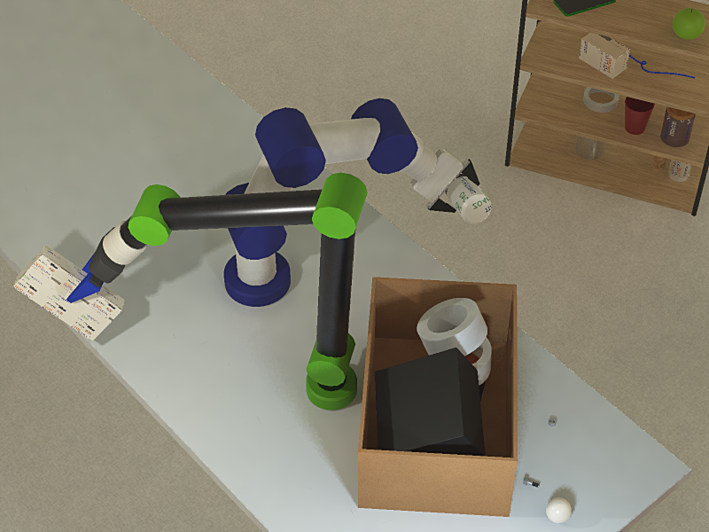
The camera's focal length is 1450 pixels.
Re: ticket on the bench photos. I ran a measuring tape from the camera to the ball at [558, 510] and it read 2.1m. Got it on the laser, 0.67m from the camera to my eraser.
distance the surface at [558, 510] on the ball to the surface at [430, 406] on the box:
0.24m
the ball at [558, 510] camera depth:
2.1m
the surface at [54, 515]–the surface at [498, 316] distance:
1.19m
